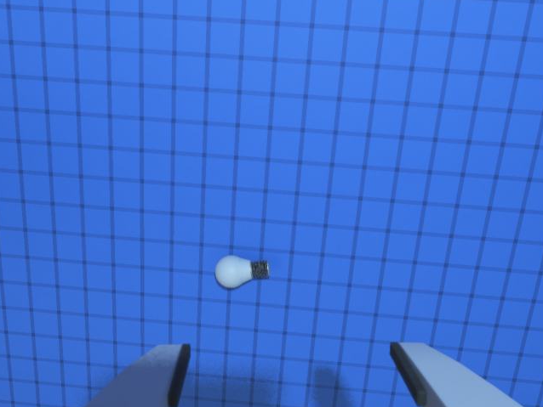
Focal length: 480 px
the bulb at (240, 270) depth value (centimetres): 30.5
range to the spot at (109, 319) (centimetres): 33.9
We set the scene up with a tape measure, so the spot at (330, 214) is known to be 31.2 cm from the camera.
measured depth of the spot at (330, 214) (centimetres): 31.2
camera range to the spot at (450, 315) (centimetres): 32.7
